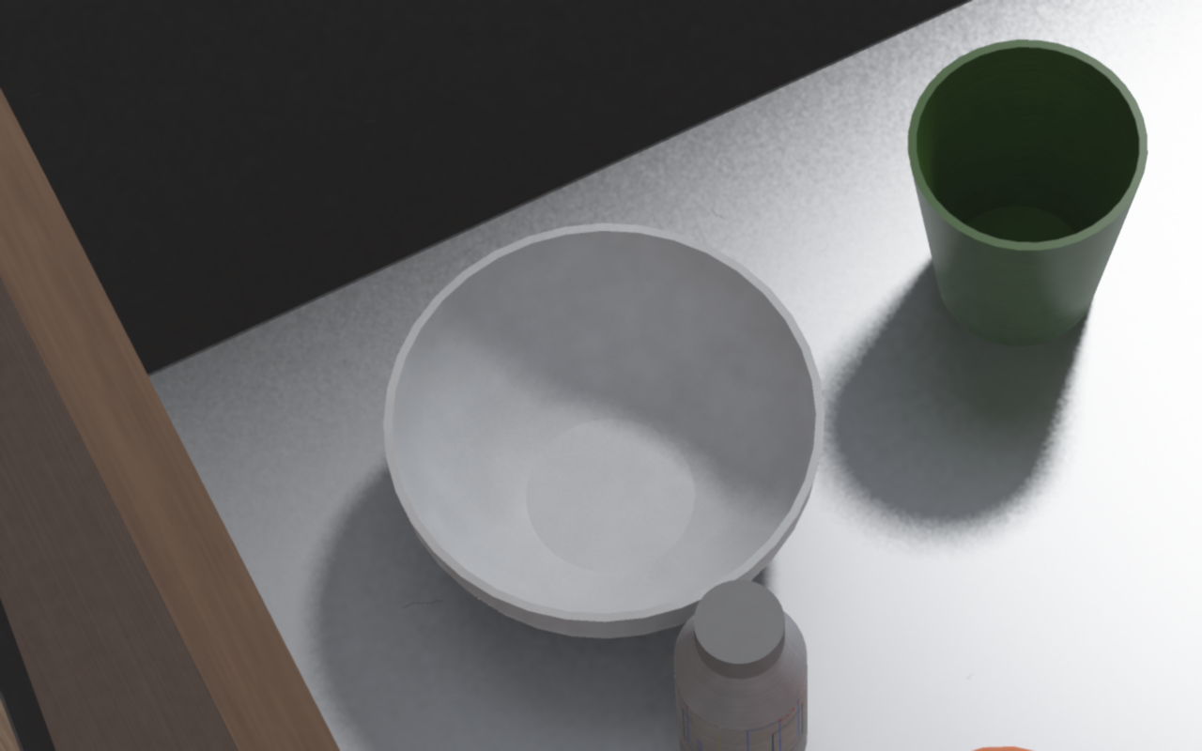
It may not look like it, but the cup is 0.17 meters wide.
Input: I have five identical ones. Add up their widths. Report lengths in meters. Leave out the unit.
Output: 0.85
